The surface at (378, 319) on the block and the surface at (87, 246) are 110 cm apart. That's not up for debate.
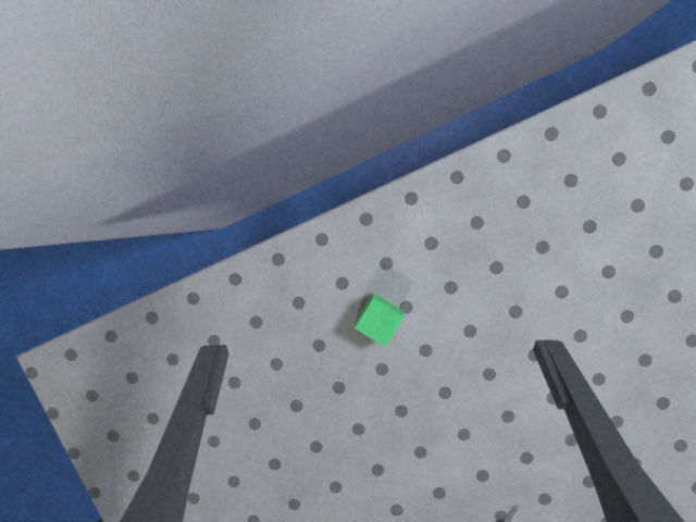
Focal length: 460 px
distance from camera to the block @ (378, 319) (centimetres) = 37.3
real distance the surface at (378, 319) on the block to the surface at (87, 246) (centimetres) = 110
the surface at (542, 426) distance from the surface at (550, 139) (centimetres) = 25
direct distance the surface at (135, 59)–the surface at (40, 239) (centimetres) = 35.7
